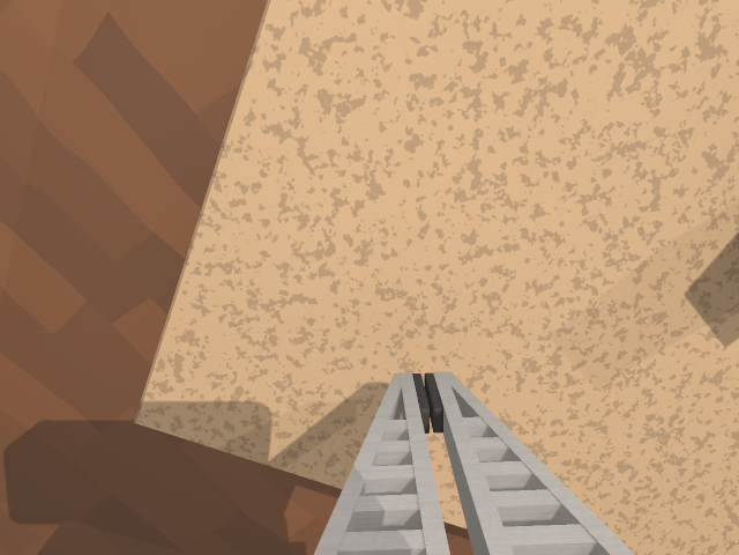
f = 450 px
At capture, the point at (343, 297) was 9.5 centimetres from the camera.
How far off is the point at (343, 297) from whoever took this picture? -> According to the information above, 9.5 centimetres.
